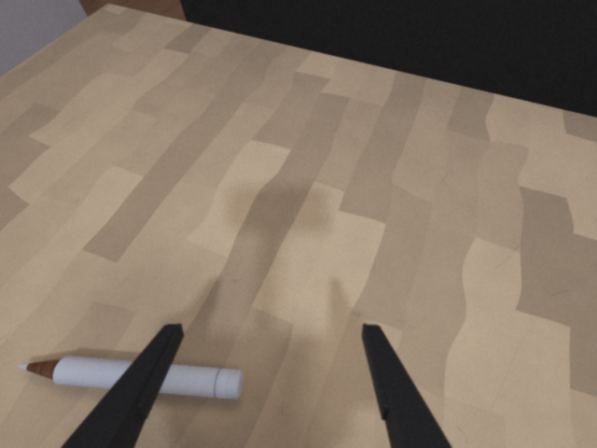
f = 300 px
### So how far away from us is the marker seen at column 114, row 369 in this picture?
154 millimetres

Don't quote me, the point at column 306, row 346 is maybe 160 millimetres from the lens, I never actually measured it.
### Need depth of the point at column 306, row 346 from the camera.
171 millimetres

